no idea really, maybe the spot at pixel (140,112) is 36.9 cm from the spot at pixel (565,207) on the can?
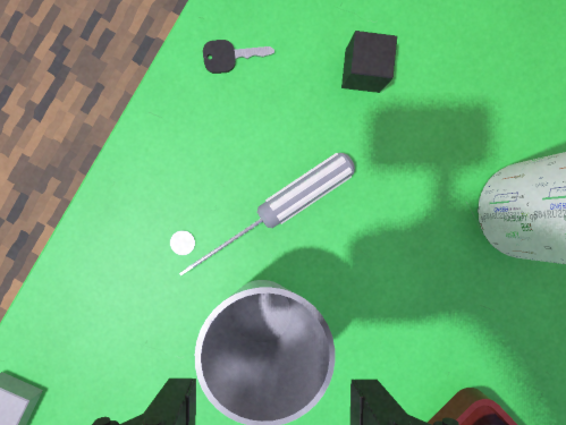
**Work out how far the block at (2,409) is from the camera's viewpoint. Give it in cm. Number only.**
24.8

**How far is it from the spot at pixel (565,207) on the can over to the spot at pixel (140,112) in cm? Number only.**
28.1

